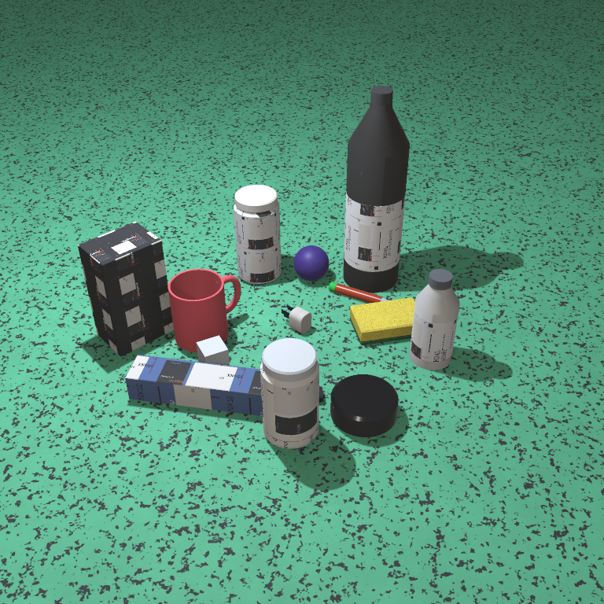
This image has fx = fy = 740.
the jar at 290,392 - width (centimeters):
7
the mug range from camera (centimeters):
101
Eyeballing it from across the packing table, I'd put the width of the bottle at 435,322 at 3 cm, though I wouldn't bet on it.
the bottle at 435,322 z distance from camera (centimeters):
97
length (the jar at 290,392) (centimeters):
14
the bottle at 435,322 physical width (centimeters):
6
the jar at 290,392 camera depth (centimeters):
84
